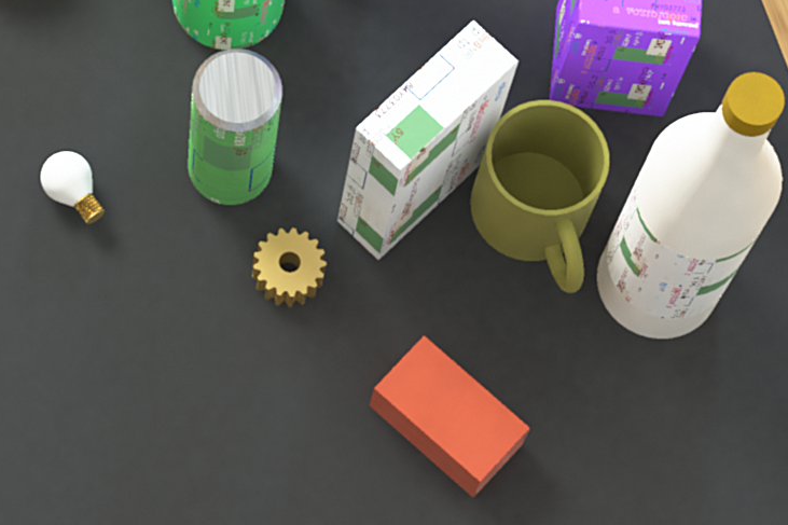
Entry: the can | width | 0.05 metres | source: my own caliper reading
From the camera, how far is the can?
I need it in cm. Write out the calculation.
Real size ≈ 5.0 cm (as stated)
Opposite edges: (191, 124), (276, 129)
Size in pixels = √((276 − 191)² + (129 − 124)²) = 85 px
Focal length ≈ 2890 px
Distance = focal length × real size / size in pixels = 2890 × 5.0 / 85 = 170.0 cm
